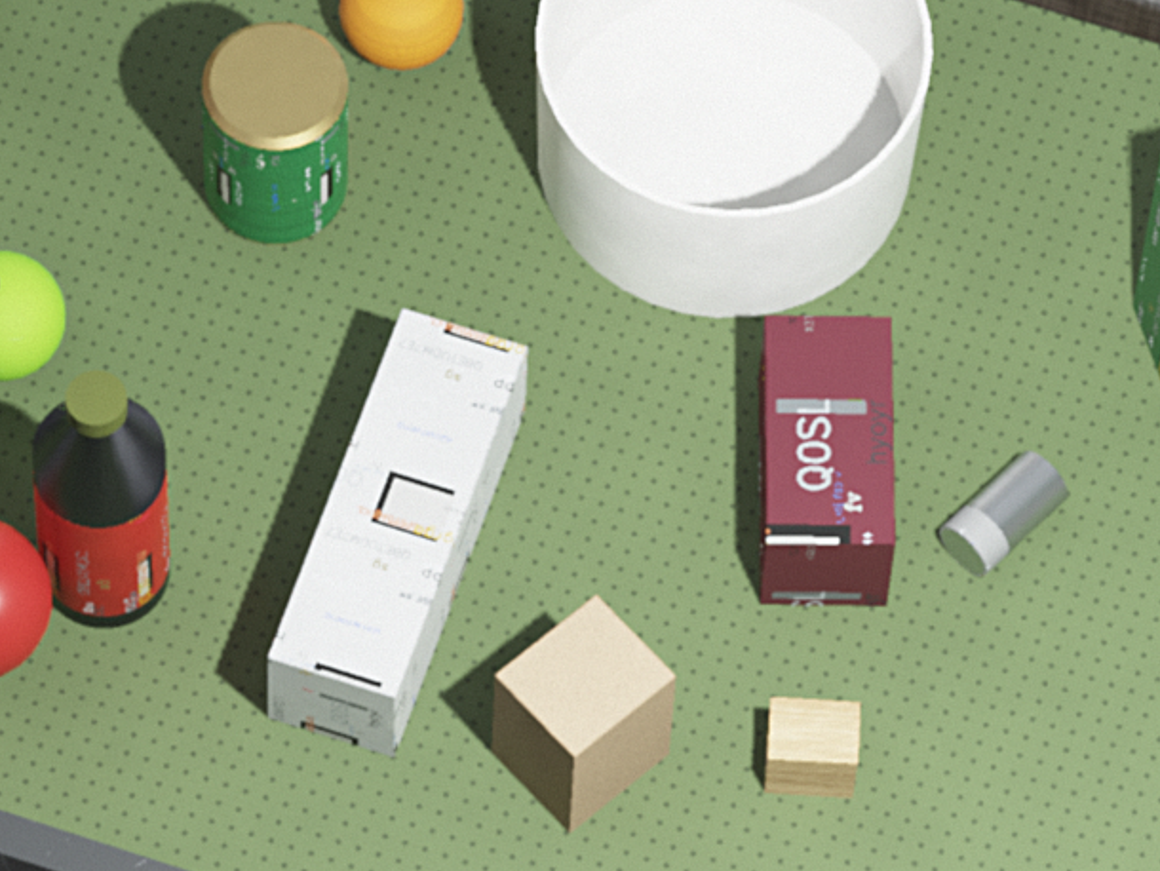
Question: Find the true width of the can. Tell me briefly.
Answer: Around 0.07 m, I'd say.

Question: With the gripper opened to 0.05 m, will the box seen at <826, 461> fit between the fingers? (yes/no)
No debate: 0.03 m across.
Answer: Yes

